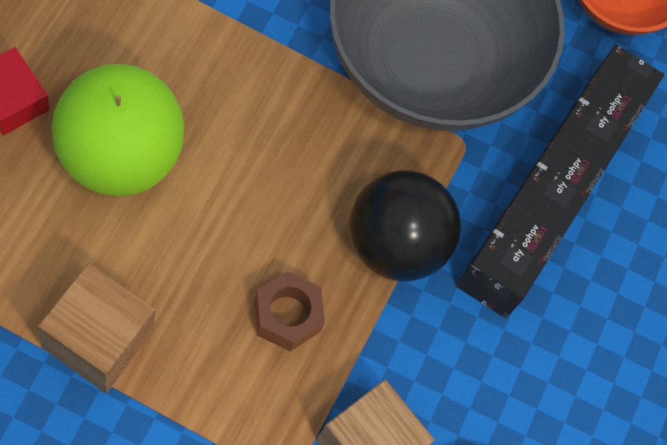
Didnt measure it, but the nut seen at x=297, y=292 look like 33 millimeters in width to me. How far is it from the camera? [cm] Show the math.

Physical size ≈ 4.3 cm
Opposite edges: (256, 295), (322, 327)
Size in the image = sqrt((322 - 256)^2 + (327 - 295)^2) = 73 px
Focal length ≈ 1430 px
Distance = focal length * physical size / size in the image = 1430 * 4.3 / 73 = 84.2 cm
